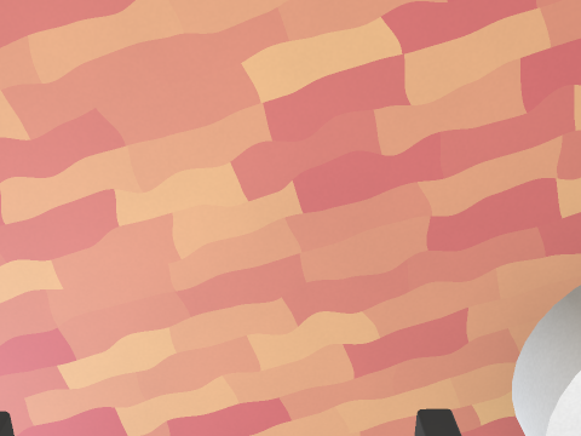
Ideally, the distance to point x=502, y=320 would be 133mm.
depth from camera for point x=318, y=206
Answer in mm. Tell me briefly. About 132mm.
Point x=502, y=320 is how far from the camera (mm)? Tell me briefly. About 145mm.
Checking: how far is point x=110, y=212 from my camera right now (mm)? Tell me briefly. Depth: 131mm.
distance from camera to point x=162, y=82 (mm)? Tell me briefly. Close to 121mm.
